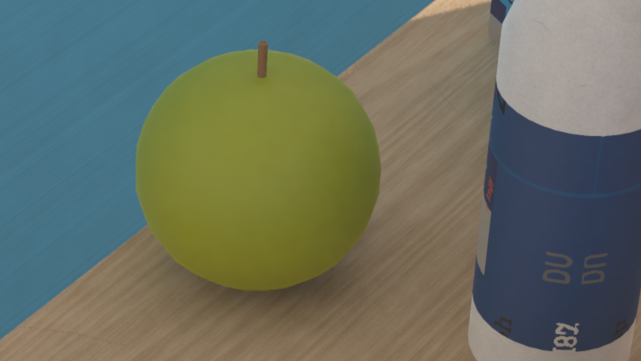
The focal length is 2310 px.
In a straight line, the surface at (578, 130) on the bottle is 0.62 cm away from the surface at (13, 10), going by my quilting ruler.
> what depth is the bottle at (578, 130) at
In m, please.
0.557 metres
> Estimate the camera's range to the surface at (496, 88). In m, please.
0.573 metres
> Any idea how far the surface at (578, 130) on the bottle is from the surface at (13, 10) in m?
0.62 cm can't be right. It looks like about 0.624 metres.
